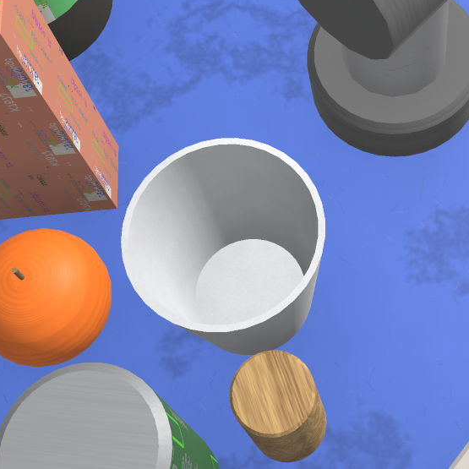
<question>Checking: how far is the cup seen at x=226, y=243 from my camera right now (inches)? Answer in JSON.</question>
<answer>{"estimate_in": 20.9}</answer>
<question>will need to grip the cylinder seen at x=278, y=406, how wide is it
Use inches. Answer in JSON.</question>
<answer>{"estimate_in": 1.3}</answer>
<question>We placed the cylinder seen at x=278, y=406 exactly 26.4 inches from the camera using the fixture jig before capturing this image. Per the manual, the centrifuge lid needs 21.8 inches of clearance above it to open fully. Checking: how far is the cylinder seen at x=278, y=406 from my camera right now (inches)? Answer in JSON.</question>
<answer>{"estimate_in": 26.4}</answer>
